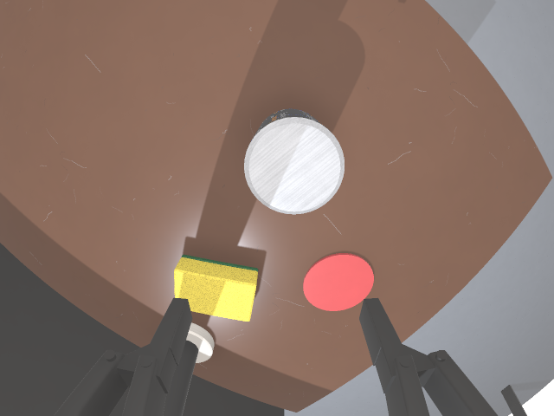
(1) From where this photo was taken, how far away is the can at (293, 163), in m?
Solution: 0.202
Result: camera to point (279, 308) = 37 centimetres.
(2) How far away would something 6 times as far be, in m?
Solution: 2.22
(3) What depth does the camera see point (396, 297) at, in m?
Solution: 0.363
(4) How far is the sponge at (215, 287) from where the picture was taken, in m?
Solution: 0.314
